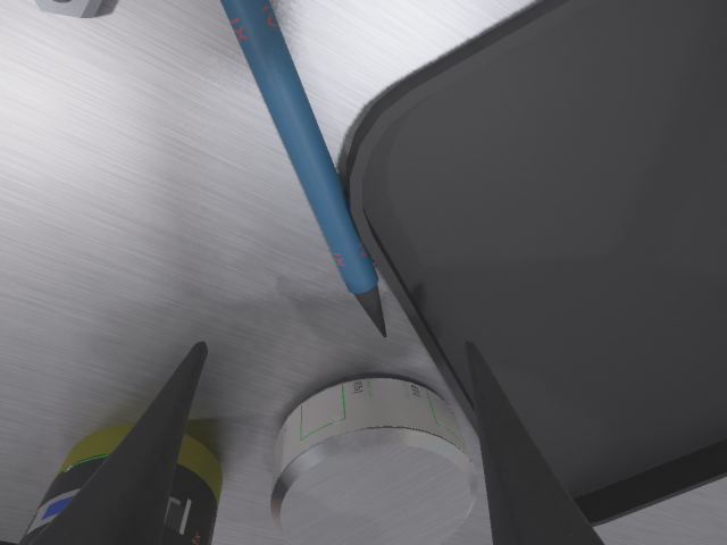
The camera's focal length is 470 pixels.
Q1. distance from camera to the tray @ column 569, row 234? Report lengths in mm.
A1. 171

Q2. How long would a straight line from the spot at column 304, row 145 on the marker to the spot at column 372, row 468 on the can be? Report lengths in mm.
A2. 119

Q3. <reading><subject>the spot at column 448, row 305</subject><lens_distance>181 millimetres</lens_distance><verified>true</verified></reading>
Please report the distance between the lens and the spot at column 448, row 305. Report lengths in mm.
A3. 181

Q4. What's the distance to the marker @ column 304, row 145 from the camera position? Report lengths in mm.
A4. 138

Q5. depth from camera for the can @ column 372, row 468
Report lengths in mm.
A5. 174

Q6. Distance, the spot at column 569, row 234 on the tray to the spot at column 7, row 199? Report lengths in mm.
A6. 191

